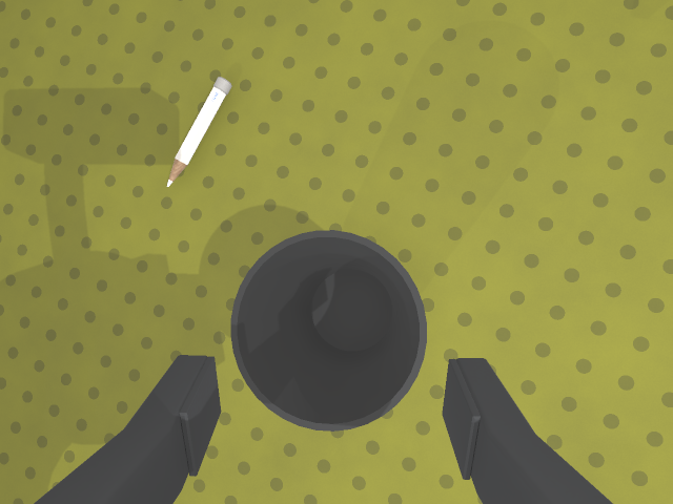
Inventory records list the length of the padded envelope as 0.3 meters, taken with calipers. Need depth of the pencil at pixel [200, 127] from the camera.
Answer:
0.283 meters
